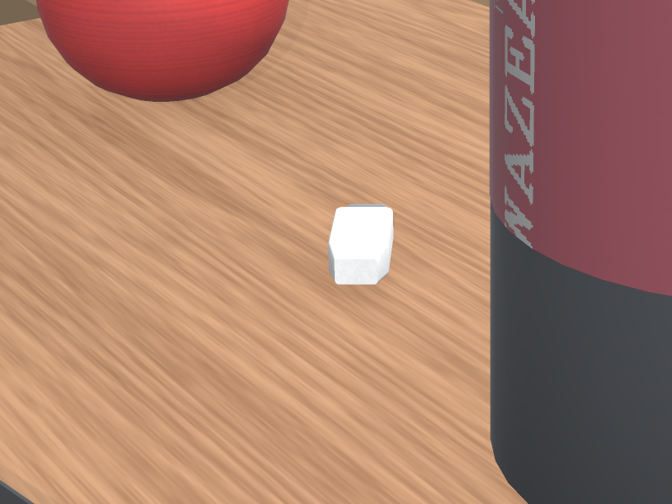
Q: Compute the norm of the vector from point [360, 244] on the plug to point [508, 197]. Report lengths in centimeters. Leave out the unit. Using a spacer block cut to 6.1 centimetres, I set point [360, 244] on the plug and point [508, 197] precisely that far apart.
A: 6.1
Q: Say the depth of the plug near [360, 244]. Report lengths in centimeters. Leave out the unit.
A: 23.4
